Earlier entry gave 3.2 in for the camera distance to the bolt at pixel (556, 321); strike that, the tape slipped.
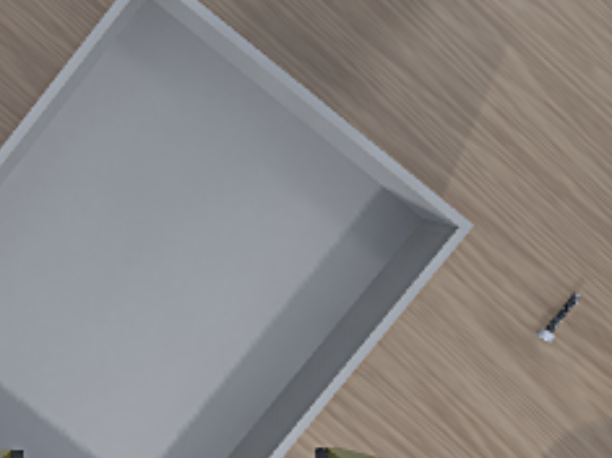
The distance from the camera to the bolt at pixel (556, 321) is 20.2 in.
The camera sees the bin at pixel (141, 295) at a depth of 18.3 in.
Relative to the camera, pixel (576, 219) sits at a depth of 20.4 in.
